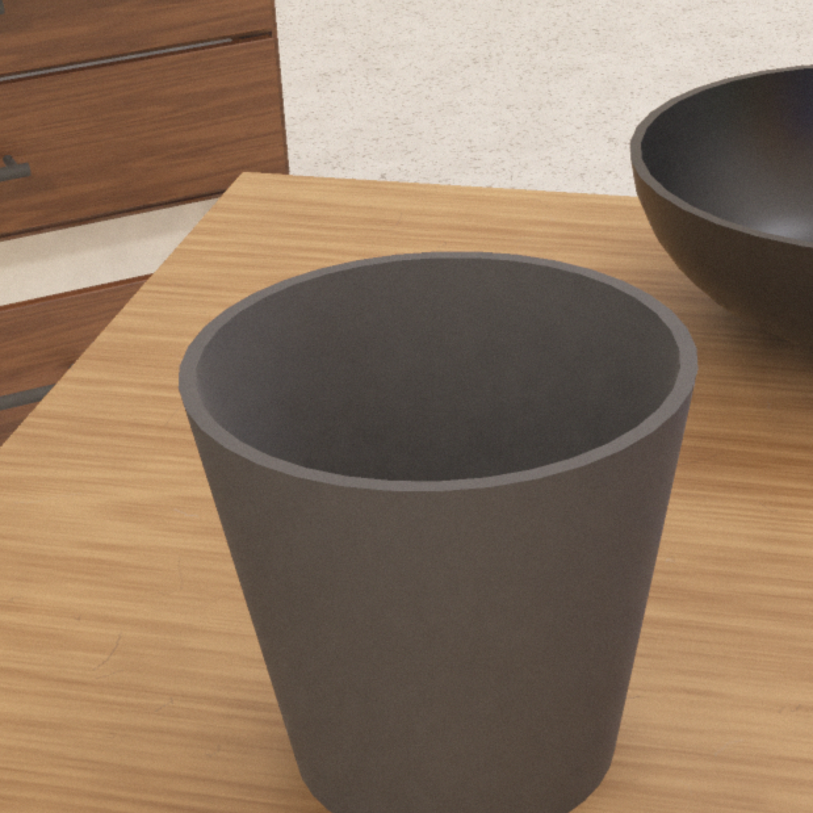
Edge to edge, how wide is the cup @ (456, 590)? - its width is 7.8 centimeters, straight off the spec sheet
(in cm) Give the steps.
Actual size ≈ 7.8 cm (your figure)
So the width is 7.8 cm.
